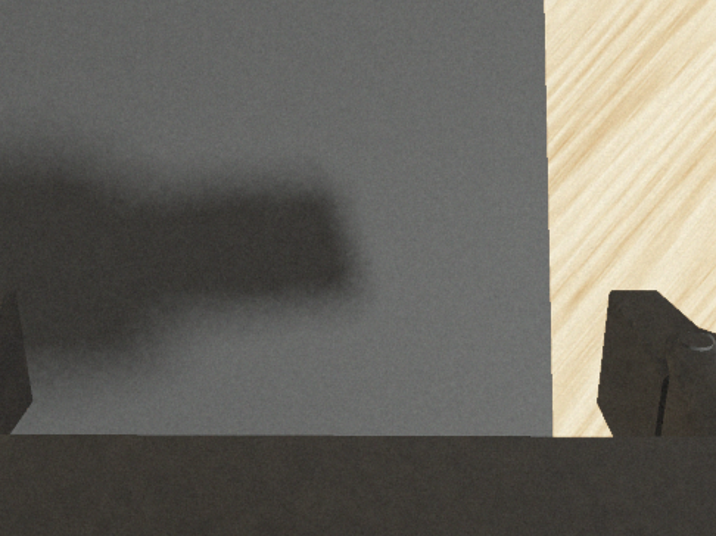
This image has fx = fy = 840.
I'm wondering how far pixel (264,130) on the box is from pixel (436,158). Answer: ~0.042 metres.
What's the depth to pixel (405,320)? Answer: ~0.204 metres.
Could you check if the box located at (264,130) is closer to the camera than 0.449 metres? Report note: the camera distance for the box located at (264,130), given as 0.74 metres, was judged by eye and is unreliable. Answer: Yes.
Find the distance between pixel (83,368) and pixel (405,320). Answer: ~0.076 metres.
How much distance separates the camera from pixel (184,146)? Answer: ~0.195 metres.
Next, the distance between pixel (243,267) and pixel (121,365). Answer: ~0.036 metres.
